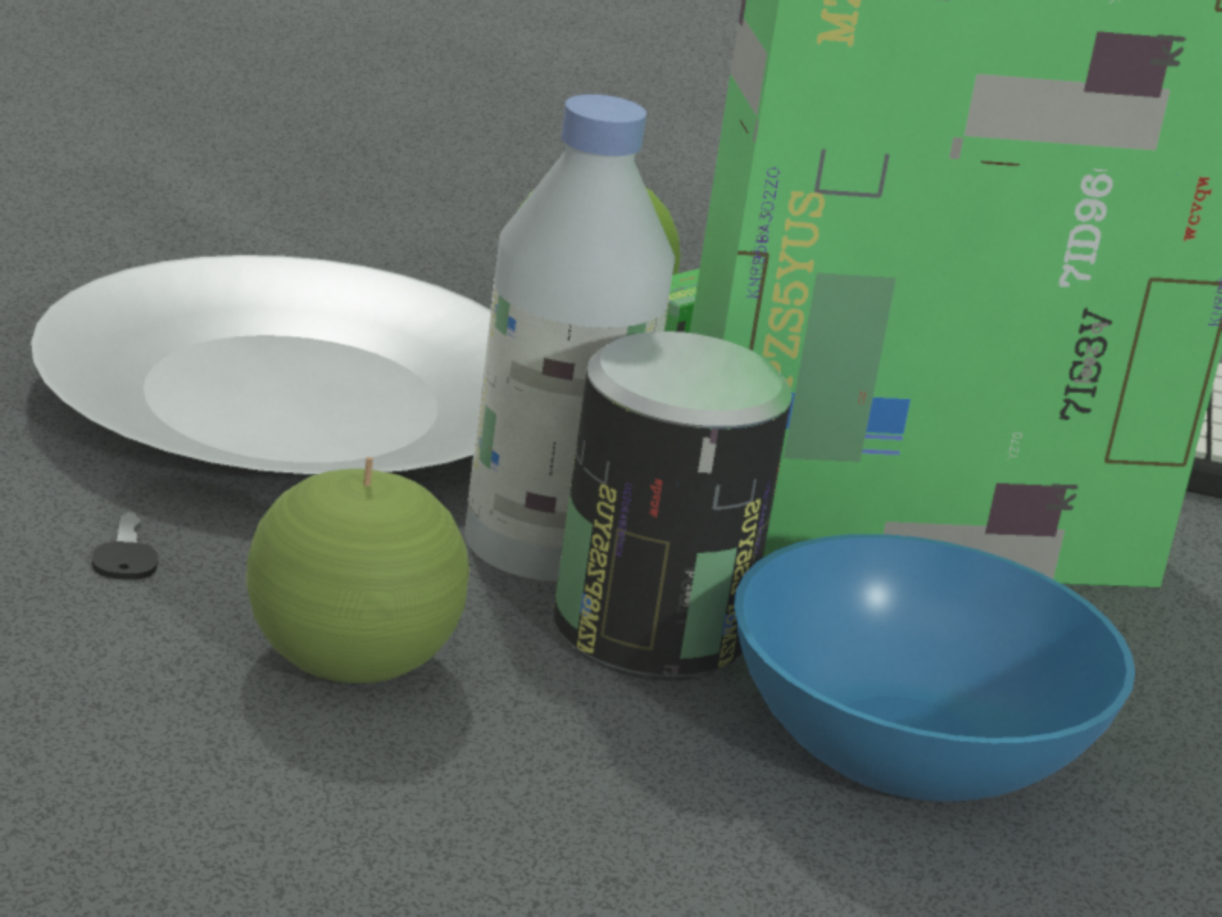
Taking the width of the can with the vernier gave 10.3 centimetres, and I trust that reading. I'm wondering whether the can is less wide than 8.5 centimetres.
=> No
